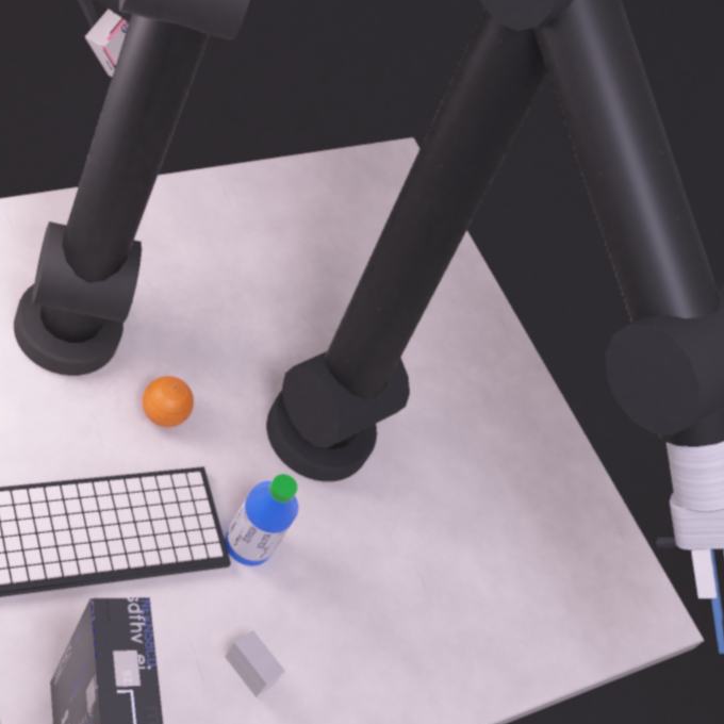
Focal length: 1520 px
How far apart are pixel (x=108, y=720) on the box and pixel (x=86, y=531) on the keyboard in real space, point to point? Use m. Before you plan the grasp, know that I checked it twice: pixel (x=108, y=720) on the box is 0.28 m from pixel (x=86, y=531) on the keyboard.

0.28 m.

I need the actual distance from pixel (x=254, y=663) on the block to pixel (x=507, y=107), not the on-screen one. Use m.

0.52 m.

